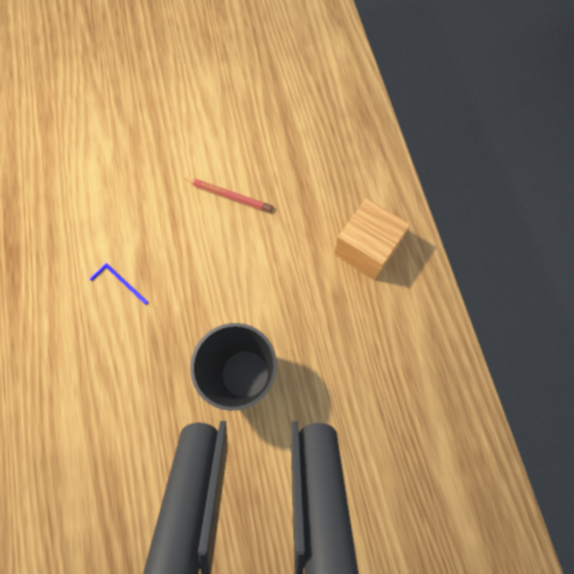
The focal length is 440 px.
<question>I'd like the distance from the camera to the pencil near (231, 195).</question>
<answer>50.4 cm</answer>
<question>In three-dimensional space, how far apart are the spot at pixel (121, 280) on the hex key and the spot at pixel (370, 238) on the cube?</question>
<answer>27.4 cm</answer>
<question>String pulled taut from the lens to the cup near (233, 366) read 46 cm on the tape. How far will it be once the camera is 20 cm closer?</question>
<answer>26 cm</answer>
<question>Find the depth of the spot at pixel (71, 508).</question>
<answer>43.1 cm</answer>
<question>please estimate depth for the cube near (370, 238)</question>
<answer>44.3 cm</answer>
